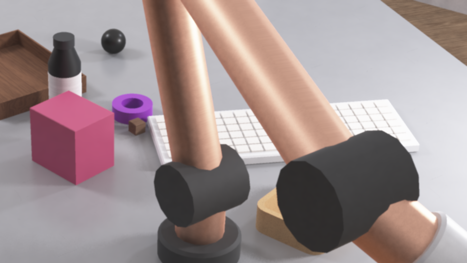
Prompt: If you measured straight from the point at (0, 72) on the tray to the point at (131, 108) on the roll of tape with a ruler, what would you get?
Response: 23 cm.

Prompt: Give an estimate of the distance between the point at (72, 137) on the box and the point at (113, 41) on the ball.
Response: 38 cm.

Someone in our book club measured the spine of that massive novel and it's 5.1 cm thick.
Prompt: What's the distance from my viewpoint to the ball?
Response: 185 cm.

